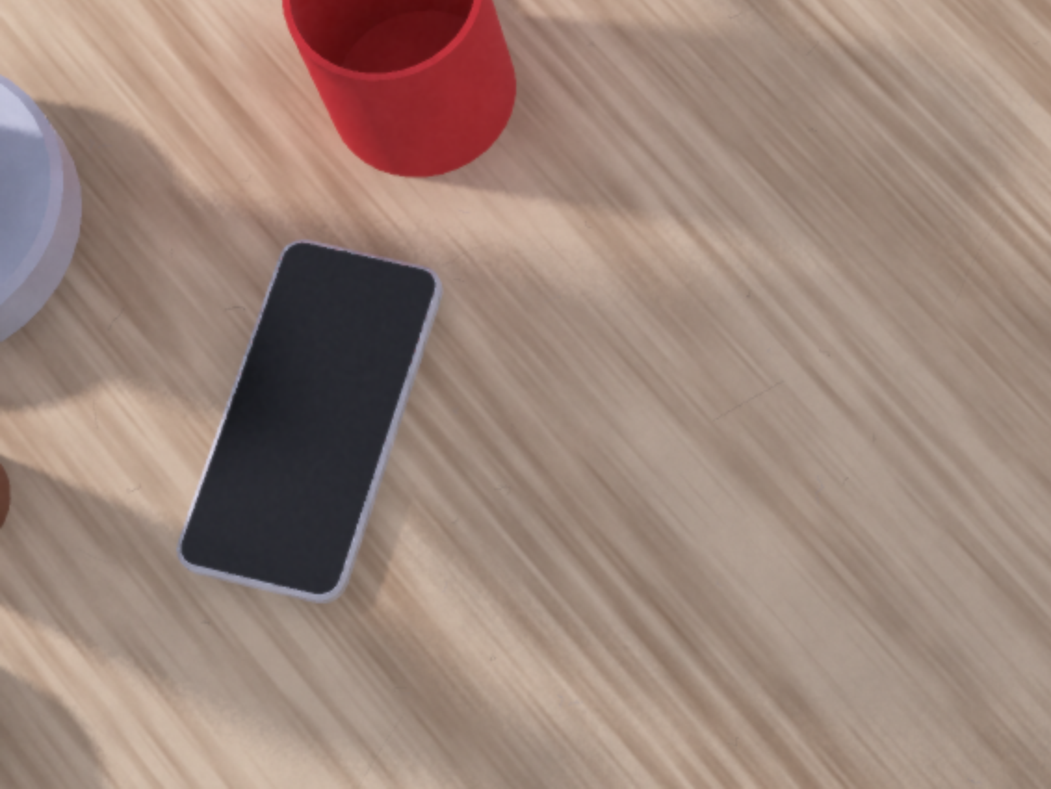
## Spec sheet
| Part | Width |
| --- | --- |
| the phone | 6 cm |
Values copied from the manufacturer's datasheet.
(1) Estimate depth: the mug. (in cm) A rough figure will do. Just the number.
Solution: 101
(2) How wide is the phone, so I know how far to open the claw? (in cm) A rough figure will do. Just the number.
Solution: 6
